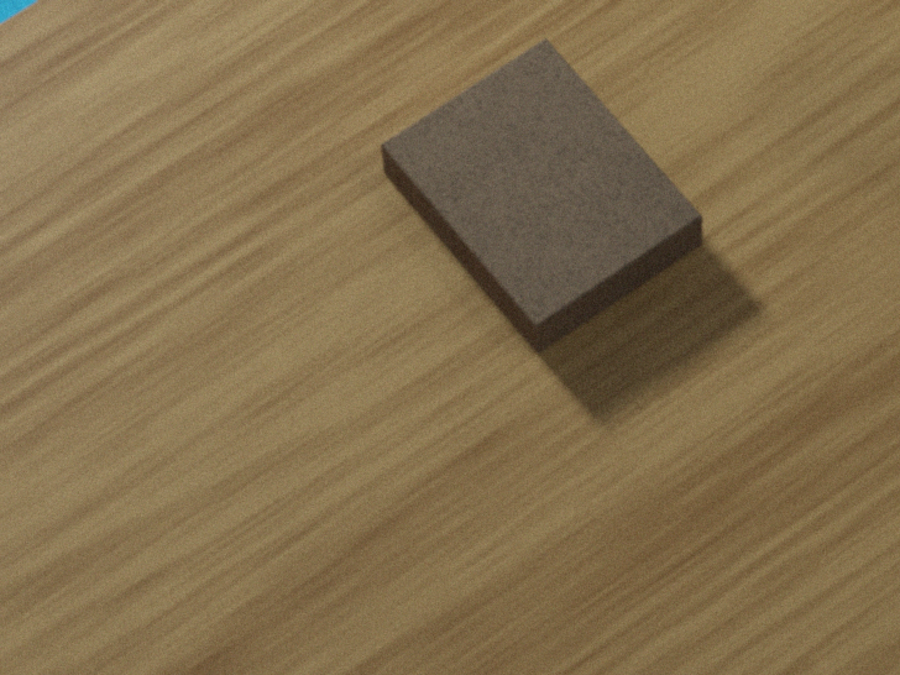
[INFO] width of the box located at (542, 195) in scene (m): 0.1
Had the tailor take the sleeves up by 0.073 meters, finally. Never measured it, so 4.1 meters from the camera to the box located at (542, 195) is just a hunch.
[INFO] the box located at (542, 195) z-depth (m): 2
